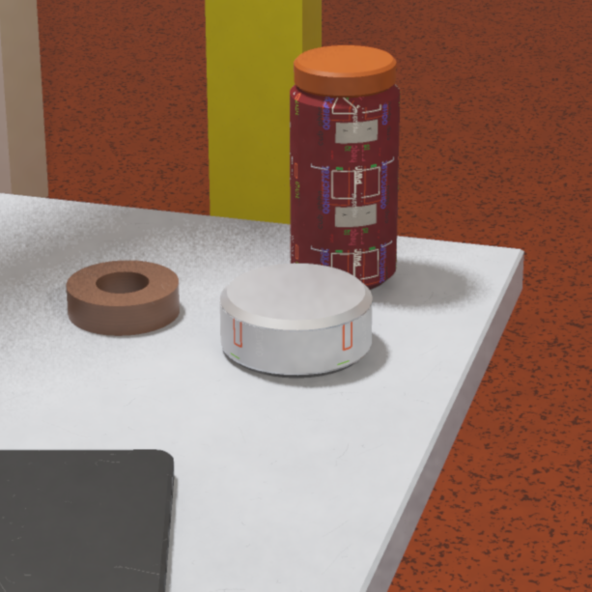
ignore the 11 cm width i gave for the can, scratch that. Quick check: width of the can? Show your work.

Depth ≈ 96.2 cm
Opposite edges: (220, 321), (371, 321)
Apparent span = 371 − 220 = 151 px
Focal length ≈ 1740 px
Real span = depth × apparent span / focal length = 96.2 × 151 / 1740 = 8.3 cm
